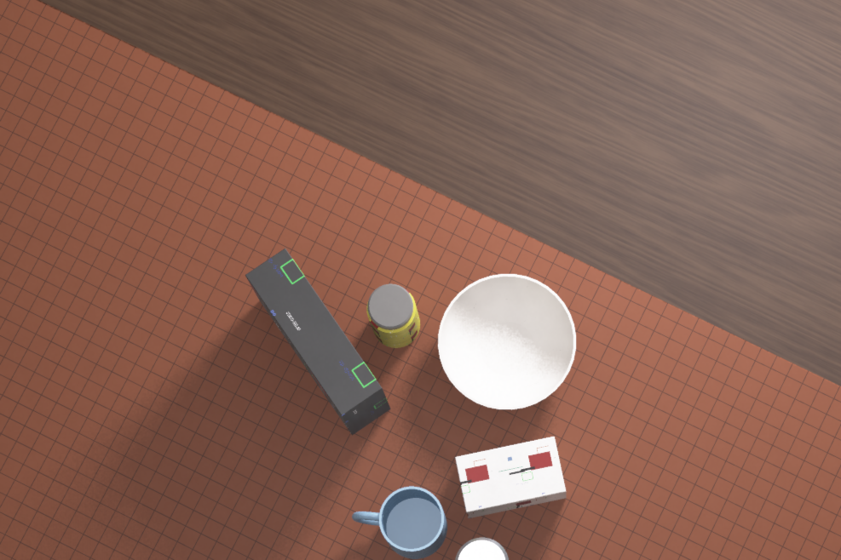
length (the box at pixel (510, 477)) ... 0.12 metres
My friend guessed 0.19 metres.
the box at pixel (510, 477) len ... 0.12 metres
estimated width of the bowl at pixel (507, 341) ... 0.17 metres
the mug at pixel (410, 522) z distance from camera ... 3.41 metres
